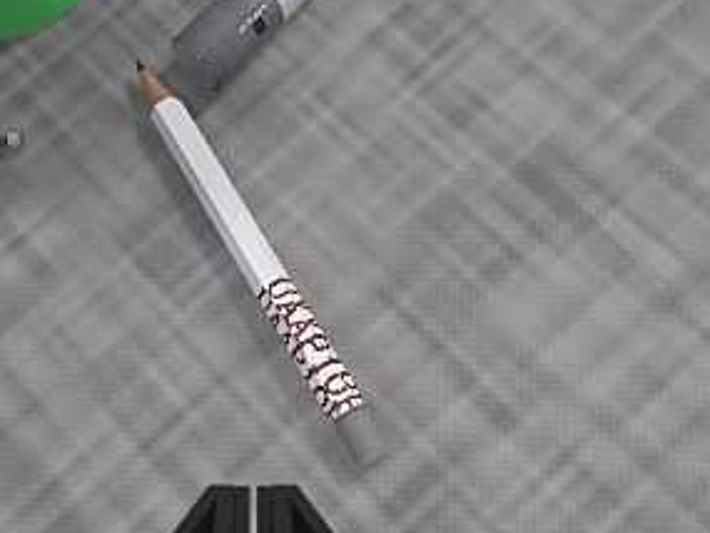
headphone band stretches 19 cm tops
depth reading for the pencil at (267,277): 19.1 cm.
